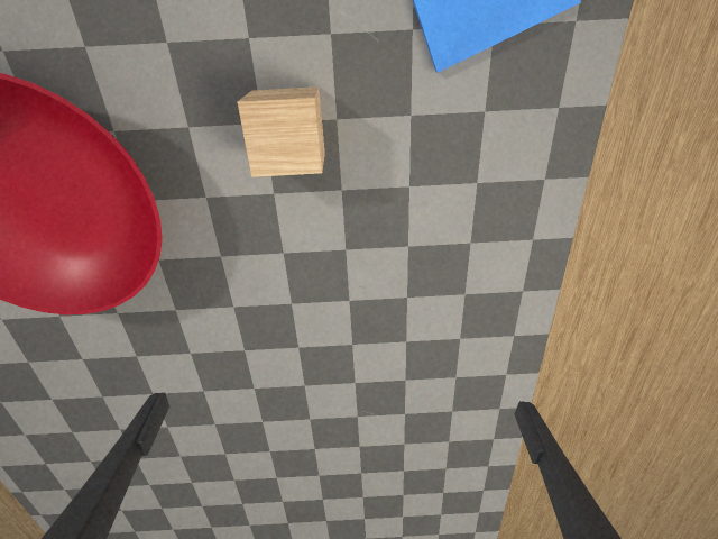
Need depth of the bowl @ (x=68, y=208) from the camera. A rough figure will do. In camera coordinates, the bowl @ (x=68, y=208) has a depth of 12 in.
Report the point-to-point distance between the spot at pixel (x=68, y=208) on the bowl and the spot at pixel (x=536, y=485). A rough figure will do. Straight-line distance, the spot at pixel (x=68, y=208) on the bowl to the spot at pixel (x=536, y=485): 91 in.
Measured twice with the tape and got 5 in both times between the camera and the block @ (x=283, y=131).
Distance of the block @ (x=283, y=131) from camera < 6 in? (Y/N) Y
